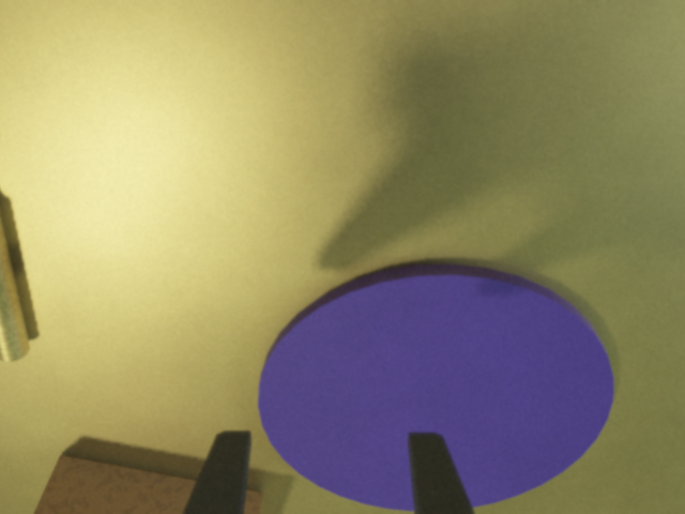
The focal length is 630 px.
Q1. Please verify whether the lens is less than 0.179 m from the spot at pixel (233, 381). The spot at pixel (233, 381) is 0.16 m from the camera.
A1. Yes

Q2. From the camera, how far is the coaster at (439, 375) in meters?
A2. Approx. 0.151 m

